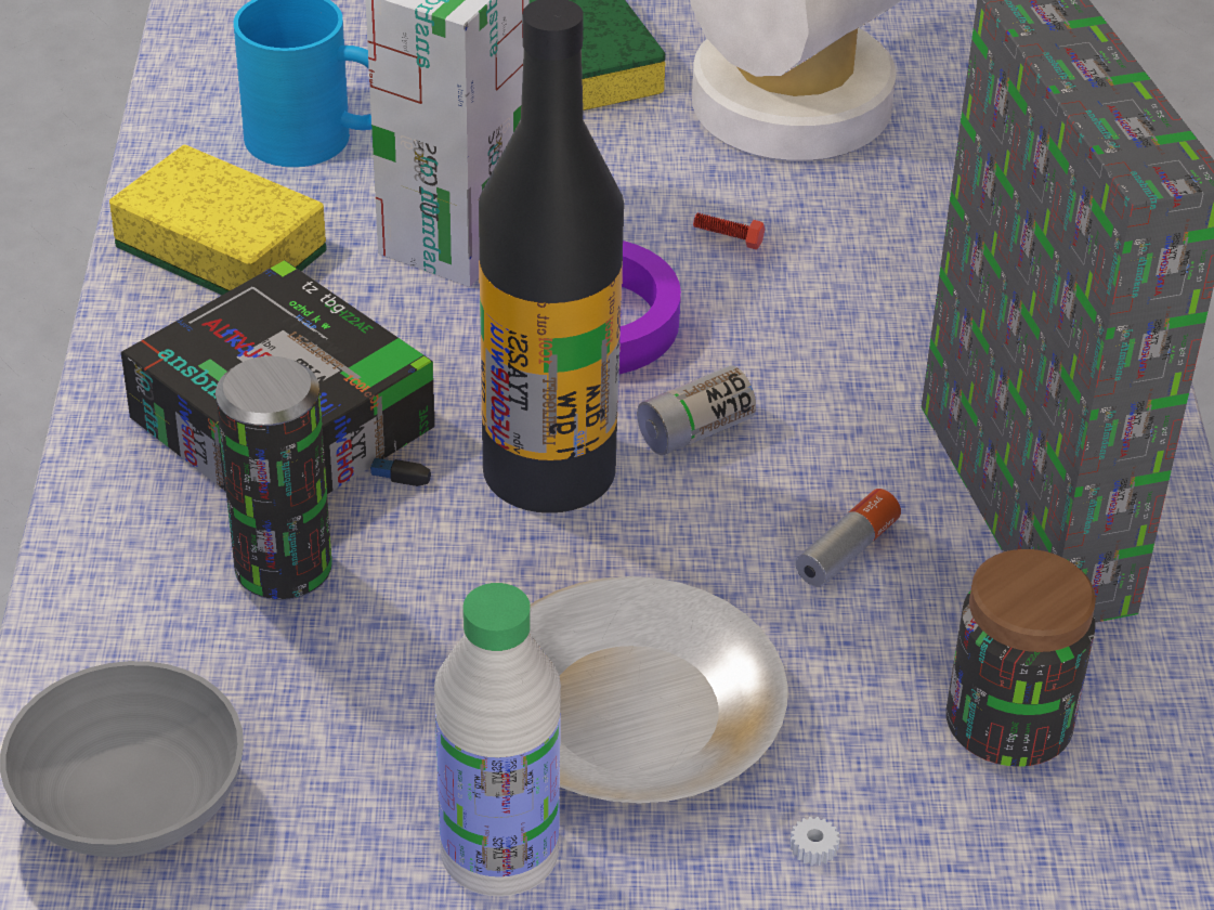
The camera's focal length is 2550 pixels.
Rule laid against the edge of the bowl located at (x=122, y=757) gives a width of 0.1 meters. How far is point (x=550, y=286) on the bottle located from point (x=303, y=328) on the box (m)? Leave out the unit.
0.17
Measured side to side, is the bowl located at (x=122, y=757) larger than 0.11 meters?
No.
